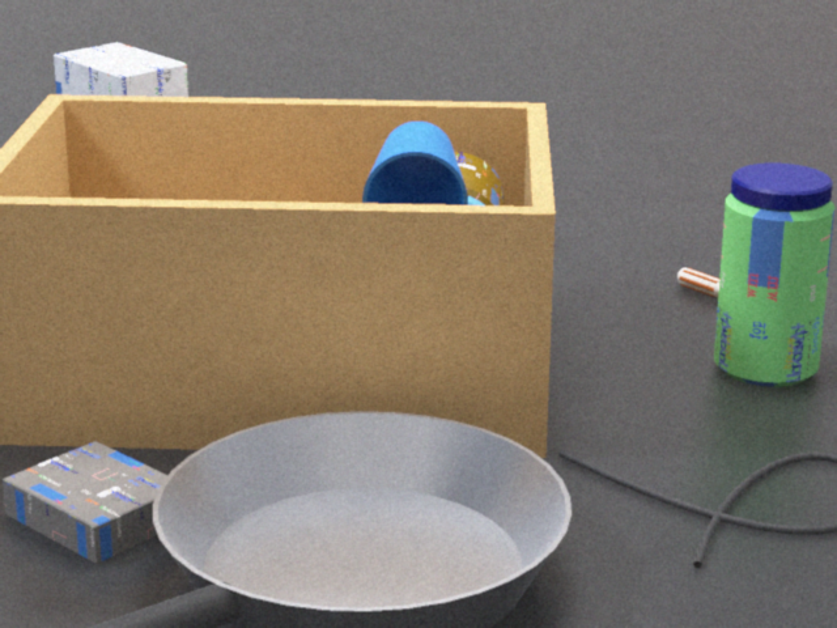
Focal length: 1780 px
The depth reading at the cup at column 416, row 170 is 127 cm.
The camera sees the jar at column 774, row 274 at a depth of 125 cm.
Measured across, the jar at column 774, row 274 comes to 7 cm.
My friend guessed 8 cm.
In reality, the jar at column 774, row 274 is 7 cm wide.
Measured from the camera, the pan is 108 cm away.
